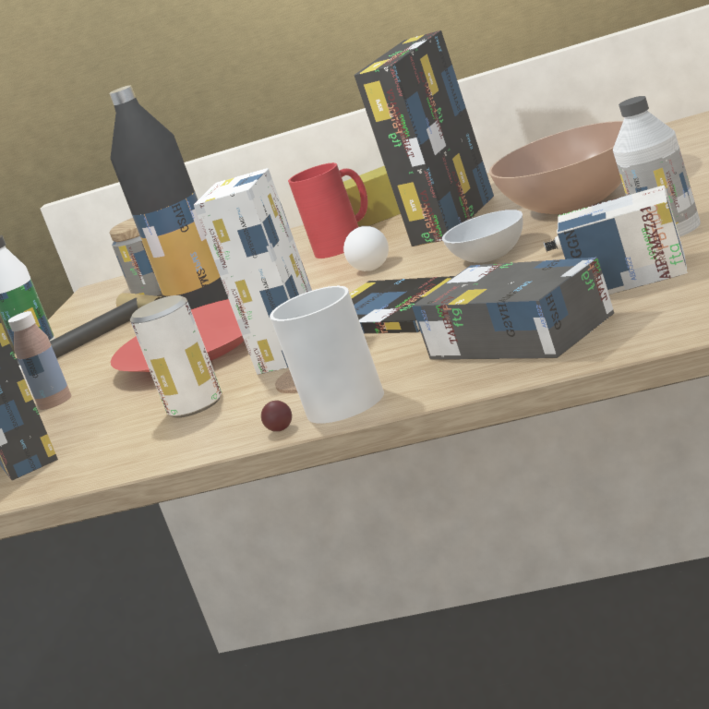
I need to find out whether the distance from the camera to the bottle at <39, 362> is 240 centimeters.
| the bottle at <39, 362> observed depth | 207 centimeters |
